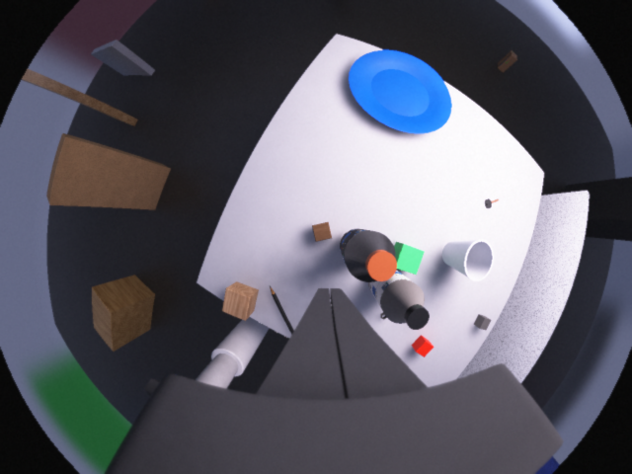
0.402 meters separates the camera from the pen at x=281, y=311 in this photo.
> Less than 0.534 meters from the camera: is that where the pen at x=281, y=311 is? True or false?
true
